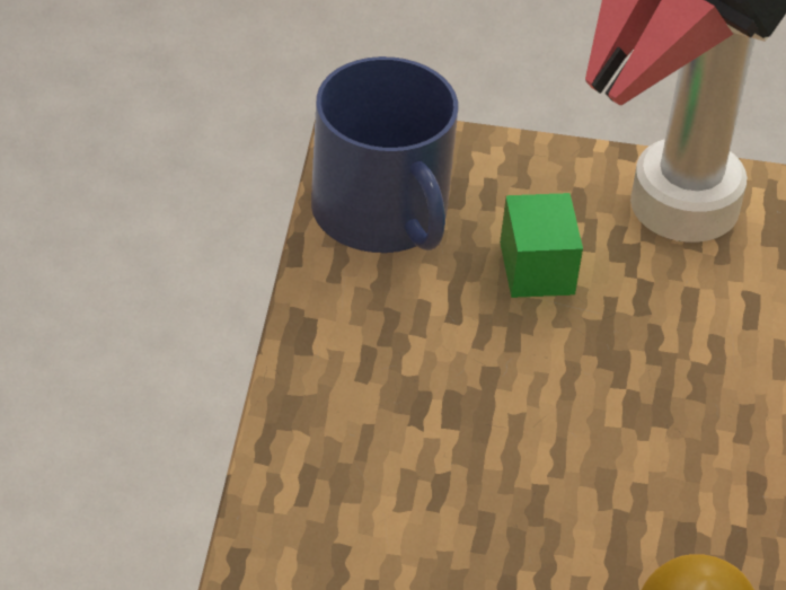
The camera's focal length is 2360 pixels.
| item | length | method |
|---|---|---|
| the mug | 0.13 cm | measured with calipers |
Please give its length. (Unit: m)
Roughly 0.13 metres. The 0.13 cm figure must have the wrong number or unit.

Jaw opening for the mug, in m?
0.09 metres

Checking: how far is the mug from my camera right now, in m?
1.47 metres

